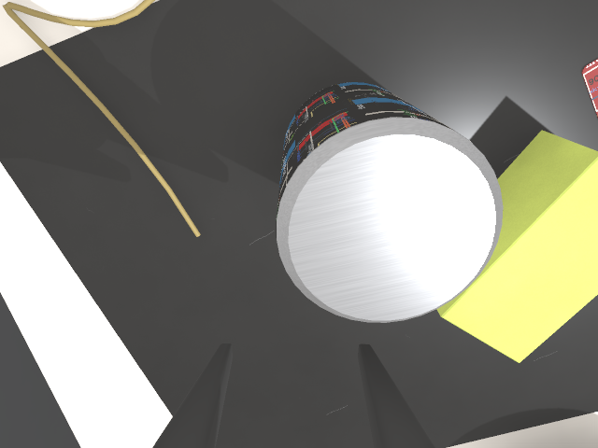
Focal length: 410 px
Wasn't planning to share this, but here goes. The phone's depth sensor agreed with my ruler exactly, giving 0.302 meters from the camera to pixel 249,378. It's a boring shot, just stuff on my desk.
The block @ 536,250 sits 0.203 meters from the camera.
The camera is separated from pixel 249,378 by 0.302 meters.
